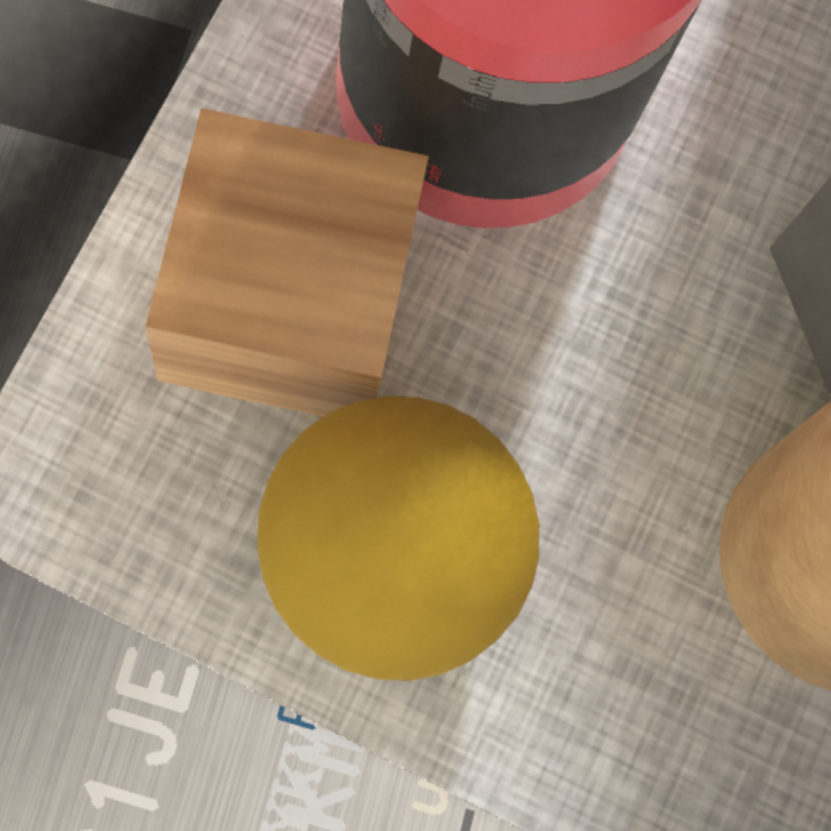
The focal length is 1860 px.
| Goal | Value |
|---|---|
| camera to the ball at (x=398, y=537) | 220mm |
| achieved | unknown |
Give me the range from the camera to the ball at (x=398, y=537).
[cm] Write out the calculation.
Physical span ≈ 4.1 cm
Opposite edges: (257, 538), (539, 538)
Apparent span = 539 - 257 = 282 px
Depth = focal length · physical span / apparent span = 1860 · 4.1 / 282 = 27.0 cm
